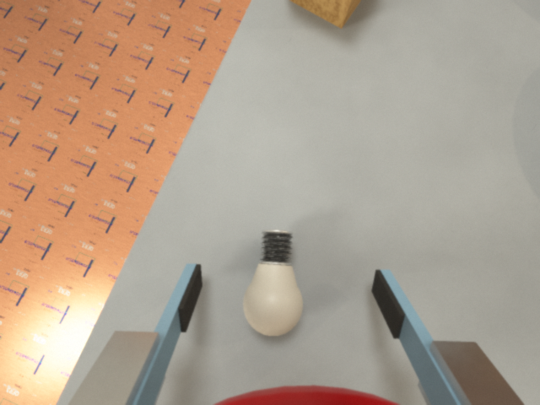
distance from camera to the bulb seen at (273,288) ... 13 centimetres
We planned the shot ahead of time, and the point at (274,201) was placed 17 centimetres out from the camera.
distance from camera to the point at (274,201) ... 17 centimetres
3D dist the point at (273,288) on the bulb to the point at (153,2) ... 153 centimetres
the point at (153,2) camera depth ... 125 centimetres
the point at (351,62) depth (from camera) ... 19 centimetres
